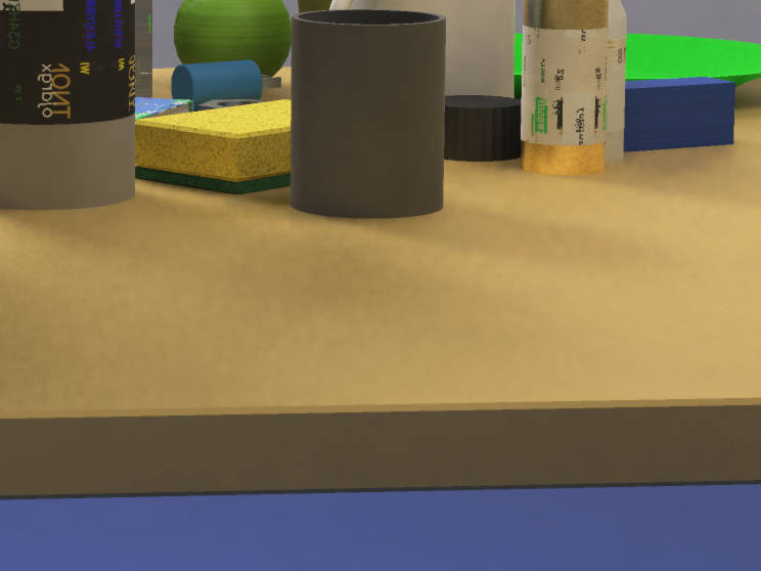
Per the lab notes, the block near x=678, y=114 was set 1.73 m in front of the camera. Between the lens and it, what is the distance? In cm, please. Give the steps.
Distance ~ 173.0 cm, as given
No estimate is needed, so the answer is 173.0 cm.
